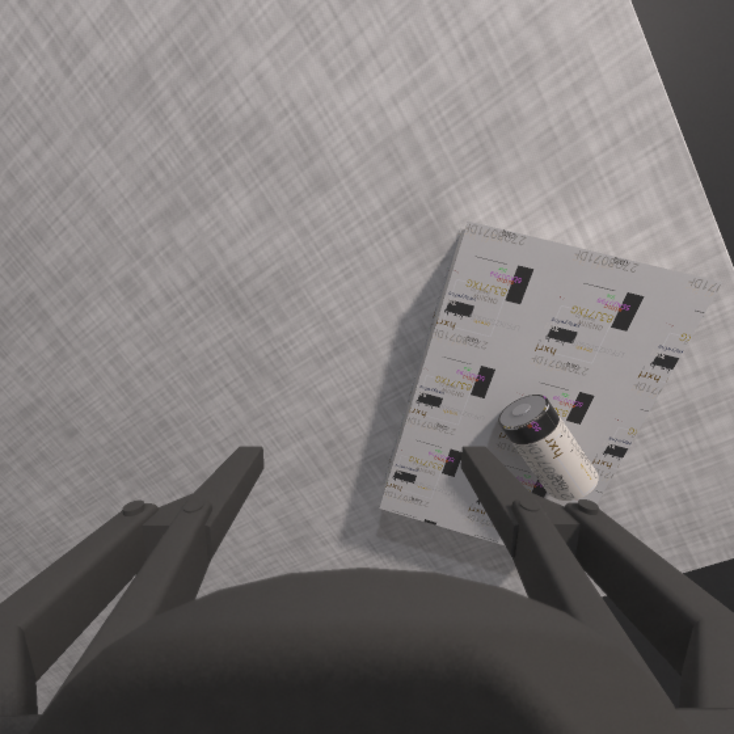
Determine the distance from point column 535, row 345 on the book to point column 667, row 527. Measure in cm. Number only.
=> 21.3
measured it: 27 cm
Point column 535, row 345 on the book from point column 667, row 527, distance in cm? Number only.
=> 27
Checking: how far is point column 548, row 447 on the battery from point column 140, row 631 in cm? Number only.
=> 26.9
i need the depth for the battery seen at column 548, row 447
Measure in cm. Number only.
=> 24.9
